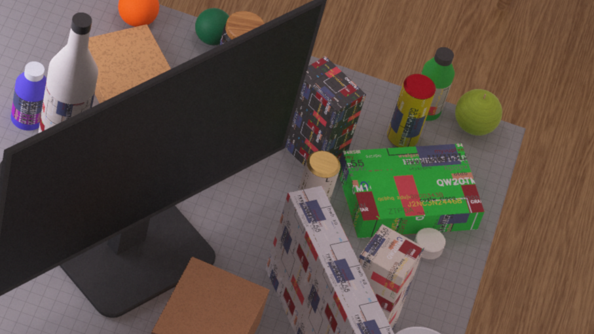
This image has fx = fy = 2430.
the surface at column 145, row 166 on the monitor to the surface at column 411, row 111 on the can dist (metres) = 0.5
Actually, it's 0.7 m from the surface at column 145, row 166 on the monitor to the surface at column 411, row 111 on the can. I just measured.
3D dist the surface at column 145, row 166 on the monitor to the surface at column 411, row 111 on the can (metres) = 0.7
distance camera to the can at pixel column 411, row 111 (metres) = 5
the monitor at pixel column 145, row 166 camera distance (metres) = 4.6
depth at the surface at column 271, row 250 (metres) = 4.8
